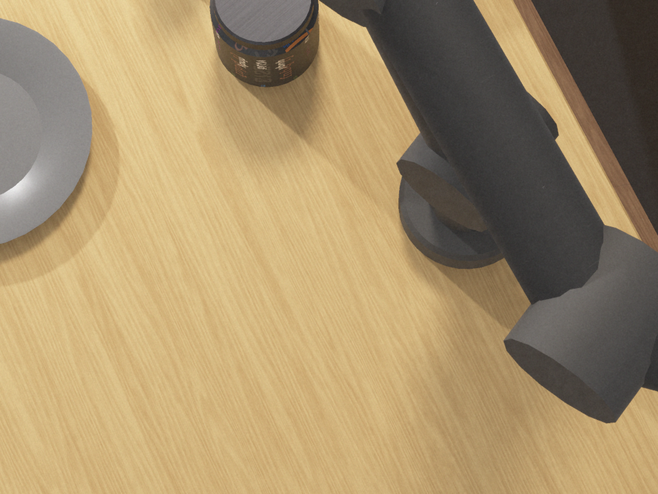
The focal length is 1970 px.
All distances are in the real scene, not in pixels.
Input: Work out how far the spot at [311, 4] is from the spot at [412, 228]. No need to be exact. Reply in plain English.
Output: My estimate is 20 cm.
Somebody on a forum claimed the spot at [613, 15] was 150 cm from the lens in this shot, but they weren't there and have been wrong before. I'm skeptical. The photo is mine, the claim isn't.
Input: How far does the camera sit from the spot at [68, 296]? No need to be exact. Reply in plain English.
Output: 163 cm.
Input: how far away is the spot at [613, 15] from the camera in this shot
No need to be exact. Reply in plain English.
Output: 226 cm or so.
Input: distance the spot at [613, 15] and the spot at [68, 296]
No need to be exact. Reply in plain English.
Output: Around 89 cm.
